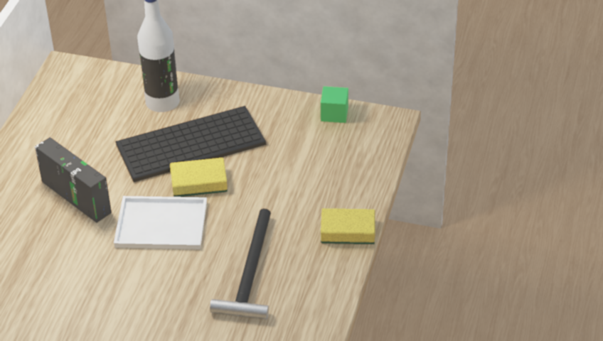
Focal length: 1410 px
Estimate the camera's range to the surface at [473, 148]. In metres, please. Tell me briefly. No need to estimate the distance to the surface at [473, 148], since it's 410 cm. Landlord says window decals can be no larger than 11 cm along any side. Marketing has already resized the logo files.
4.1 m.
